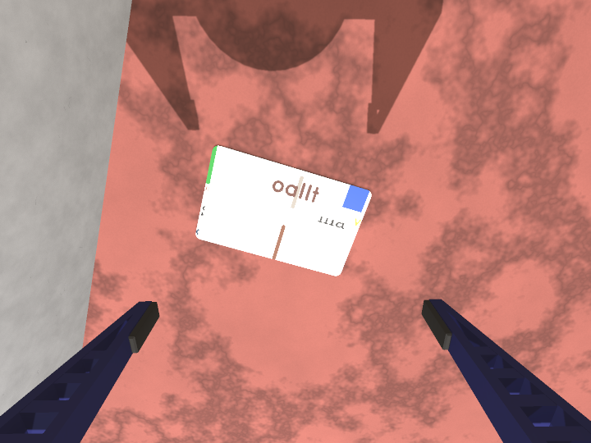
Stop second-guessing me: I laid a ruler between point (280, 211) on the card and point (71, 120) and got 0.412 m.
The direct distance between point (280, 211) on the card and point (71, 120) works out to 0.412 m.
